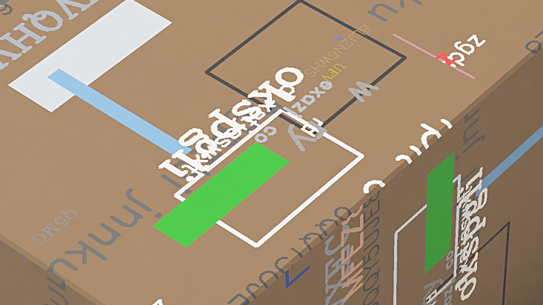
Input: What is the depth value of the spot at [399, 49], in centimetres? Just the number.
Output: 47
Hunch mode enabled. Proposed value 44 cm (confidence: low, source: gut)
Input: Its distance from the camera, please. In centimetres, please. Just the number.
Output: 47
